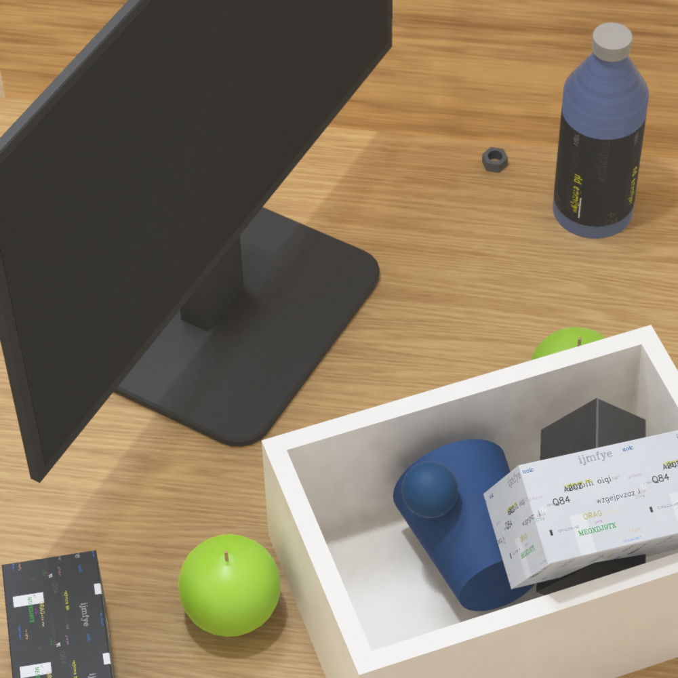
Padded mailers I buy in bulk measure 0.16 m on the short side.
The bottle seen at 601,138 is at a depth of 1.7 m.
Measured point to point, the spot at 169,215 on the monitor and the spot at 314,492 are 0.23 m apart.
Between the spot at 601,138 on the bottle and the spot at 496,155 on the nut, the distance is 0.16 m.
